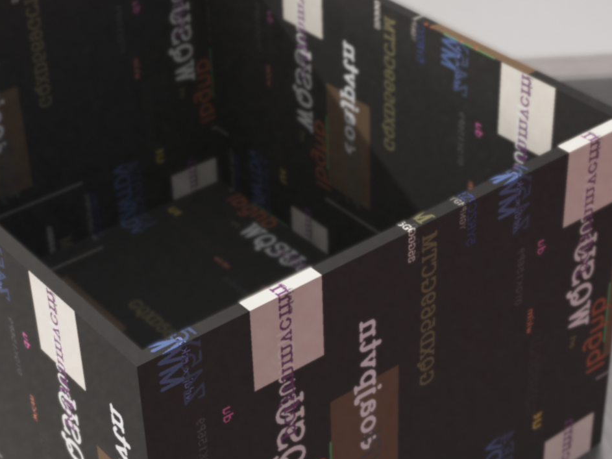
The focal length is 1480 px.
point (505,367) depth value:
26.2 cm
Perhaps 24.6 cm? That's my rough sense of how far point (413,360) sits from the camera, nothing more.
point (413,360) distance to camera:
24.4 cm
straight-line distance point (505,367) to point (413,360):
2.6 cm
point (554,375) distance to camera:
27.4 cm
